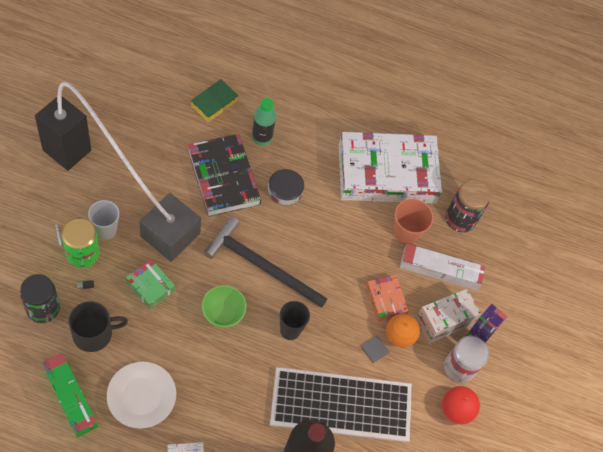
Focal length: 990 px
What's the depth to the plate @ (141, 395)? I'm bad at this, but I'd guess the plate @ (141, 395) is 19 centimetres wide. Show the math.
True size ~ 14.3 cm
Opposite edges: (116, 419), (165, 371)
Apparent size = sqrt((165 - 116)**2 + (419 - 371)**2) = 69 px
Depth = focal length * true size / apparent size = 990 * 14.3 / 69 = 205.2 cm
